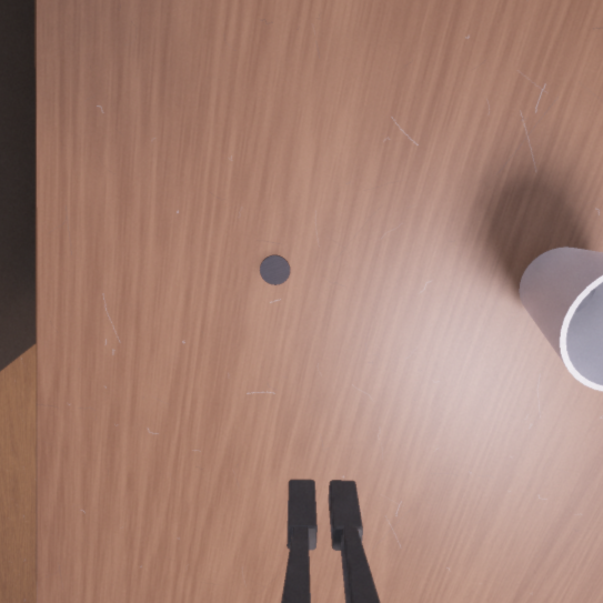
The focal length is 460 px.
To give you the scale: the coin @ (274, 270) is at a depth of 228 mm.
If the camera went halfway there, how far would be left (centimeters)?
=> 11.4
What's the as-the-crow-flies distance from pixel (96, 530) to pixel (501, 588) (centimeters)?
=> 26.4
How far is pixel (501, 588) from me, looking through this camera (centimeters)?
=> 30.3
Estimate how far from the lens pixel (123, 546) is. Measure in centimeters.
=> 29.4
